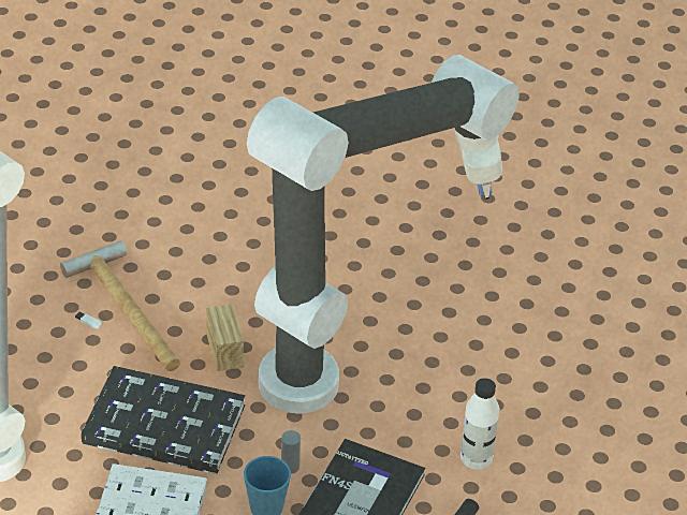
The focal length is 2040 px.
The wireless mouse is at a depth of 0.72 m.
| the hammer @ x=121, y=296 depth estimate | 3.3 m |
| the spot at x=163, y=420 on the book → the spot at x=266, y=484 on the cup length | 0.2 m |
